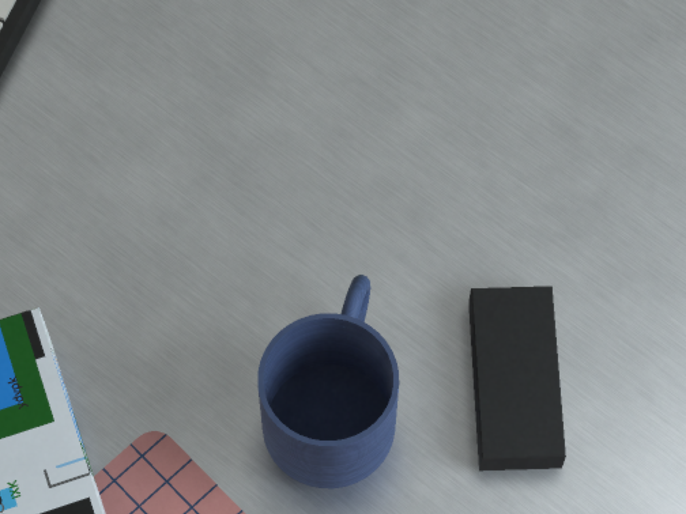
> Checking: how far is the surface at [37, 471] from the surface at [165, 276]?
154 mm
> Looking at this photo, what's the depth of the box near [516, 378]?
1115 mm
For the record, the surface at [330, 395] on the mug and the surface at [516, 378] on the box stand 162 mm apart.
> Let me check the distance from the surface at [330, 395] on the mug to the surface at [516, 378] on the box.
162 mm
